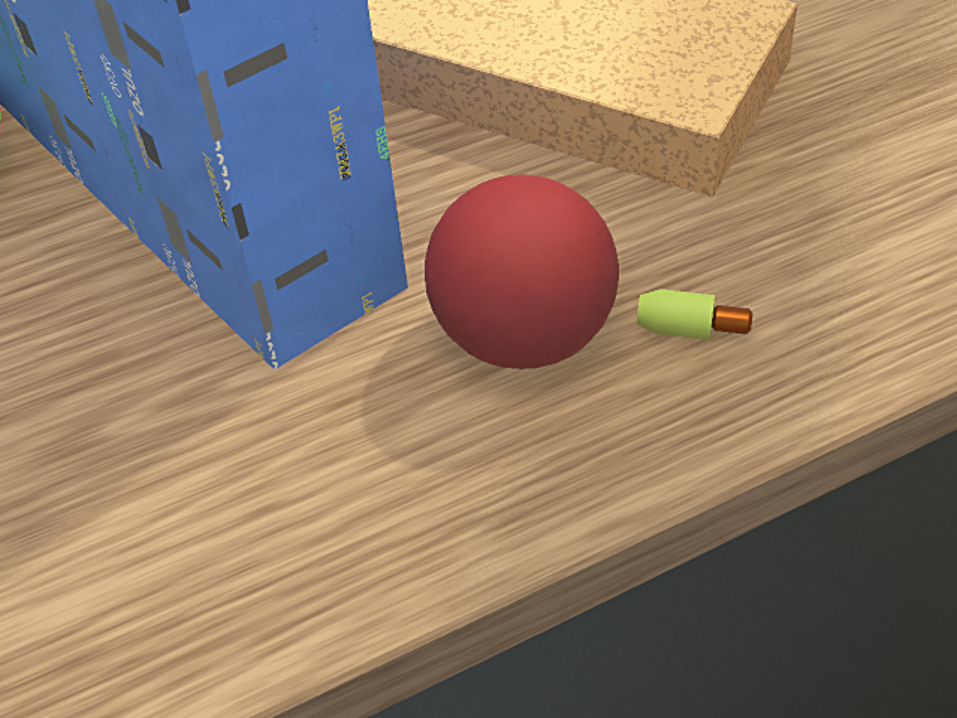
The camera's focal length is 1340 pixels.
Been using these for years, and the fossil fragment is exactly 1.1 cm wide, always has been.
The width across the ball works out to 6.3 cm.
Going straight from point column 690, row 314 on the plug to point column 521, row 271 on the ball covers 7.4 cm.
